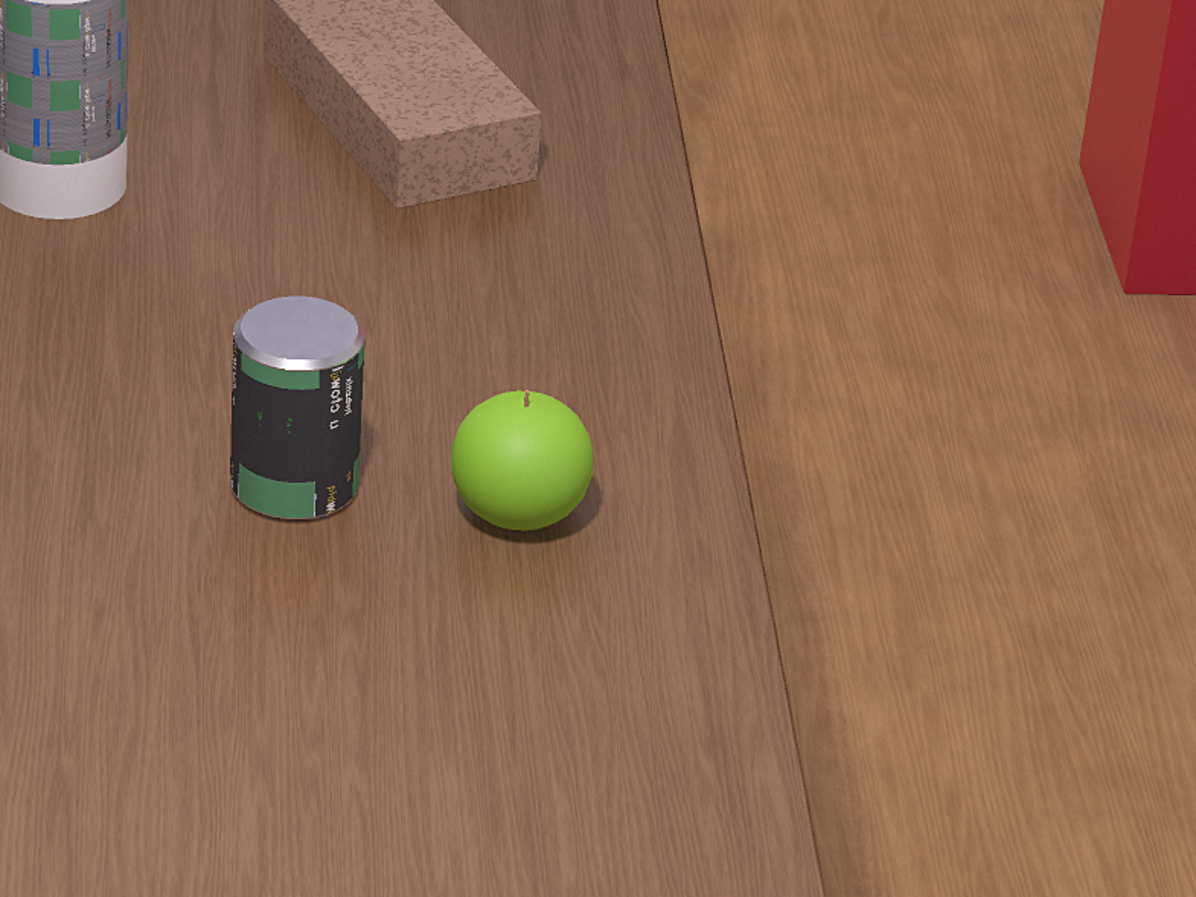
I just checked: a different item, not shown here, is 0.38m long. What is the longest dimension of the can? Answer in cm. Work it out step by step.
Distance from the camera ≈ 228.2 cm
Edges: (293, 520), (300, 298)
Apparent size = √((300 − 293)² + (520 − 298)²) = 222 px
Focal length ≈ 4030 px
Actual size = distance from the camera × apparent size / focal length = 228.2 × 222 / 4030 = 12.6 cm
